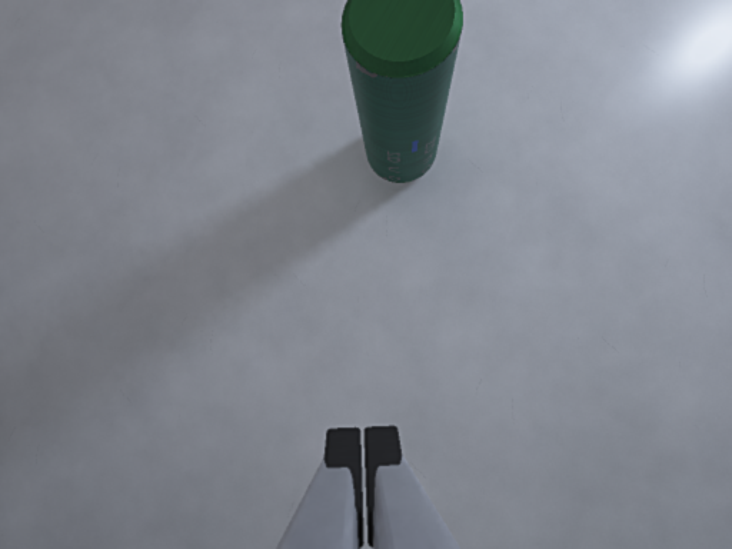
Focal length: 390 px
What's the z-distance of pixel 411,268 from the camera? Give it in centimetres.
around 28.6cm
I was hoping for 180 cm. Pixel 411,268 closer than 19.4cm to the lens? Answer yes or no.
no
